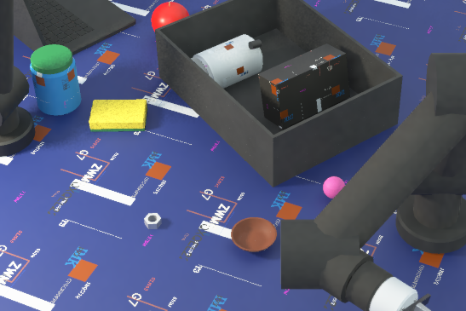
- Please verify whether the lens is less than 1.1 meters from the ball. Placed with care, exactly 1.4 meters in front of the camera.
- no
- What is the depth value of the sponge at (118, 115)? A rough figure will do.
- around 1.5 meters
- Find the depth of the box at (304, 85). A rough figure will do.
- around 1.5 meters
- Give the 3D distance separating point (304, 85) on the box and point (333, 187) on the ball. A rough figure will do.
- around 0.2 meters
